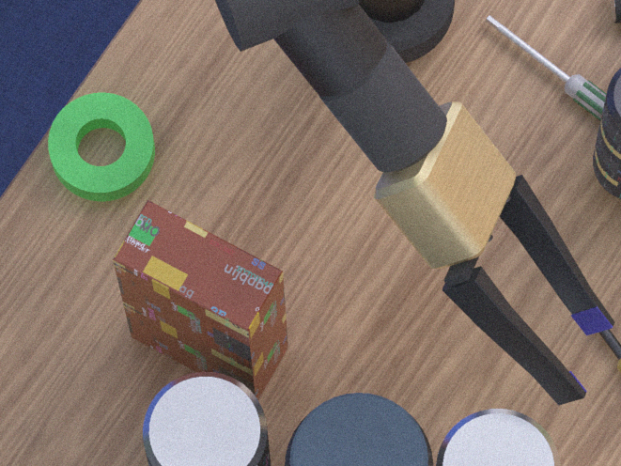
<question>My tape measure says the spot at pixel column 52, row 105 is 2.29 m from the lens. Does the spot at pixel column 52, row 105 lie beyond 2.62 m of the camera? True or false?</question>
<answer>False</answer>
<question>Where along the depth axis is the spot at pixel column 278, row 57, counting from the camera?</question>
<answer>It's 1.64 m away.</answer>
